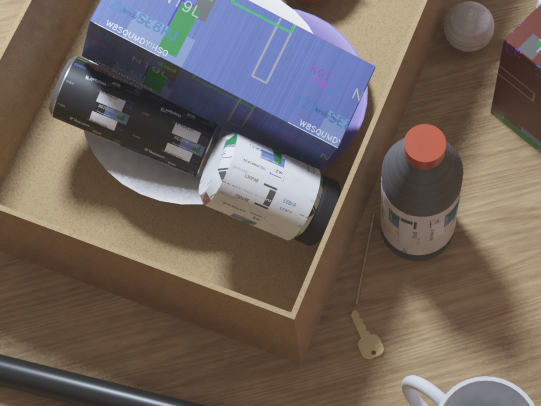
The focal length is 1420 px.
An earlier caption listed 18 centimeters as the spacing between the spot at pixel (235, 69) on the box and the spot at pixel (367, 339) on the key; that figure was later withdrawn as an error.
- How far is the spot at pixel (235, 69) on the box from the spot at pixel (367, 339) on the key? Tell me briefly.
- Just about 24.4 centimeters.
